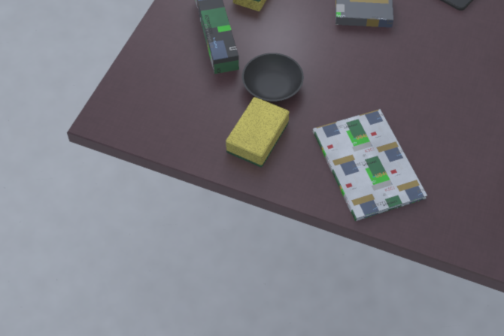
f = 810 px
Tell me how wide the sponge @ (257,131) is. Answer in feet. 0.2 feet
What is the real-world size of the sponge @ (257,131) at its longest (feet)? 0.3 feet
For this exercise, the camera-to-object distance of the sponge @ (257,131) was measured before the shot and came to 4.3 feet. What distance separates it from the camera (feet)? 4.3 feet
